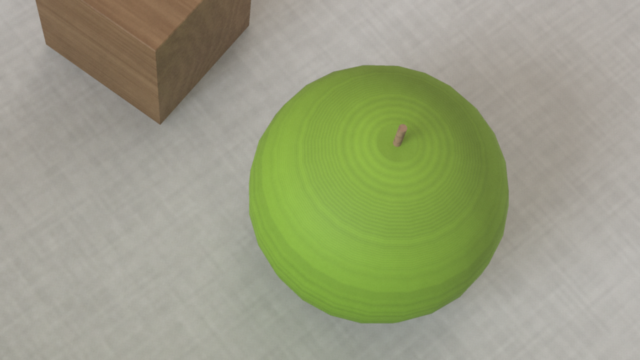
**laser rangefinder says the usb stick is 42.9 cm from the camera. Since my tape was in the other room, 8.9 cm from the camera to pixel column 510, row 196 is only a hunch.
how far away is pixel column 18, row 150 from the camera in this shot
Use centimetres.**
40.6

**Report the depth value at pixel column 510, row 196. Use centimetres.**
41.8

